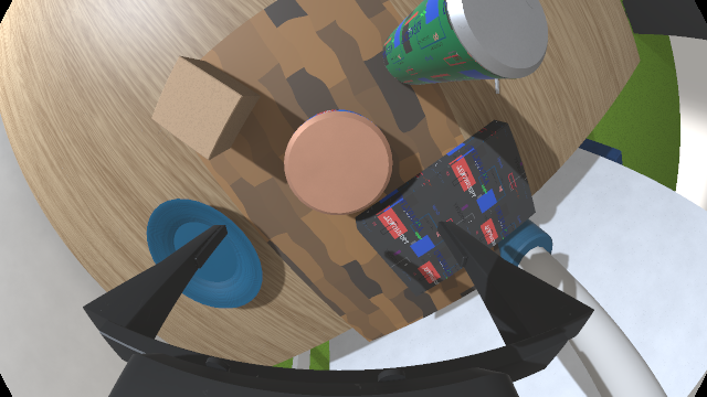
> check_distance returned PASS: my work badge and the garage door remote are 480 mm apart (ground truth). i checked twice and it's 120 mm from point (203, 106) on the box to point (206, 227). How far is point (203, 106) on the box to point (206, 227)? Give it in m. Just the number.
0.12
